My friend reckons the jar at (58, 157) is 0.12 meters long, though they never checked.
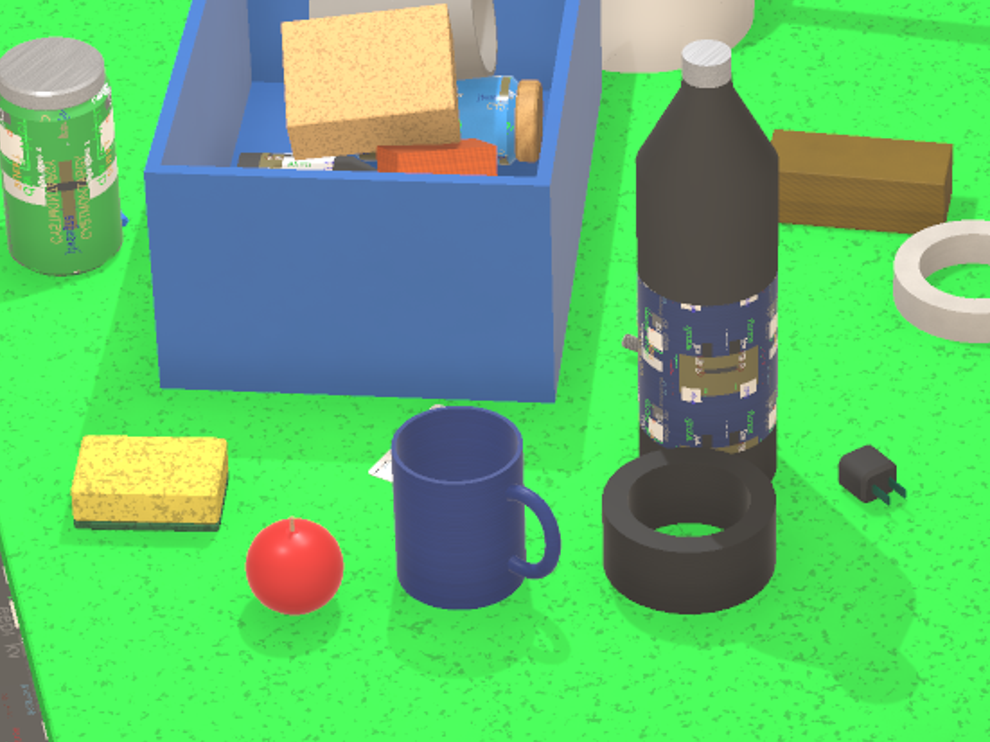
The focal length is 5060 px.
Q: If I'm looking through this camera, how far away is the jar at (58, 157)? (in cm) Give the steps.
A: Physical span ≈ 16.3 cm
Opposite edges: (47, 37), (68, 275)
Span in the image = √((68 - 47)² + (275 - 37)²) = 239 px
Distance from the camera = focal length × physical span / span in the image = 5060 × 16.3 / 239 = 345.1 cm
